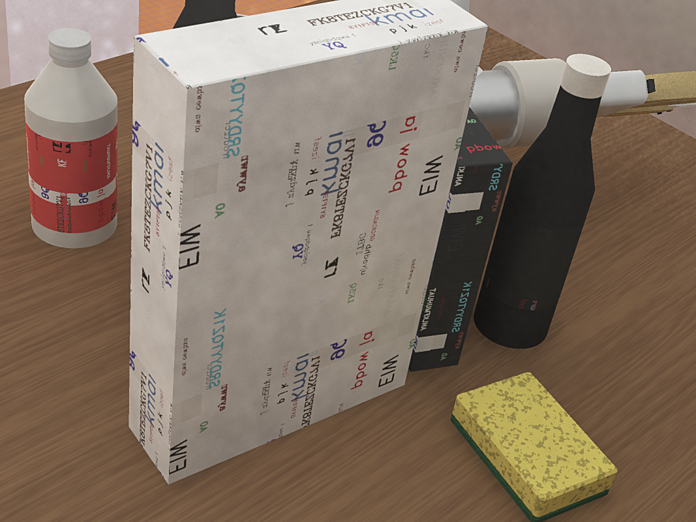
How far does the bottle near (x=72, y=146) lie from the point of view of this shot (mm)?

796

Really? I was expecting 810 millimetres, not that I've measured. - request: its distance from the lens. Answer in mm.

796

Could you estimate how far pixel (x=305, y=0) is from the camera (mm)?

3397

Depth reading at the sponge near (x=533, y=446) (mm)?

715

